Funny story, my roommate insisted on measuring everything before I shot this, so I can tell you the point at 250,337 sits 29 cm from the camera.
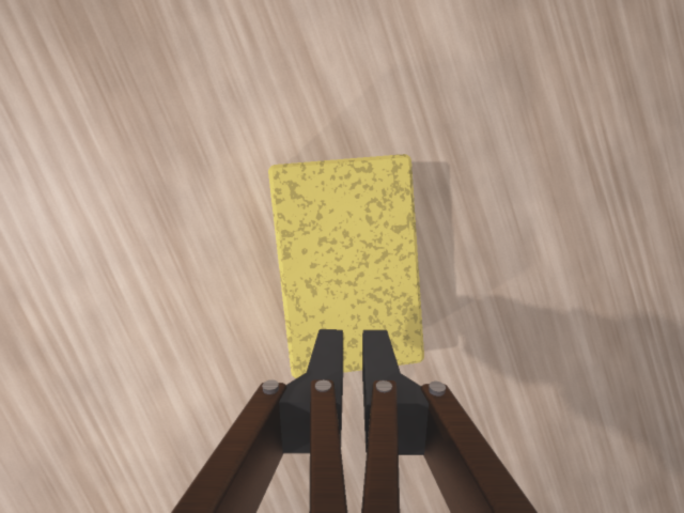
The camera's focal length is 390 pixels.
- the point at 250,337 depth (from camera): 29 cm
